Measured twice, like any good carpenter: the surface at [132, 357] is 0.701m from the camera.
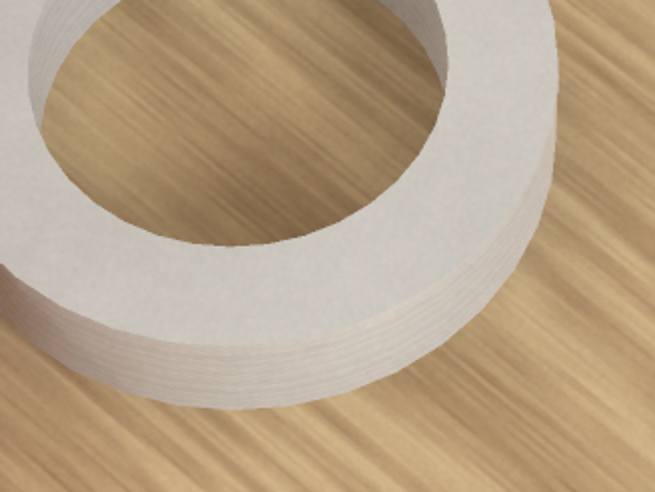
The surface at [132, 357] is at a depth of 0.701m.
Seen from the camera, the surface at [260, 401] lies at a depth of 0.709m.
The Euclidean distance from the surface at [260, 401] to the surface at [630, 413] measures 0.066m.
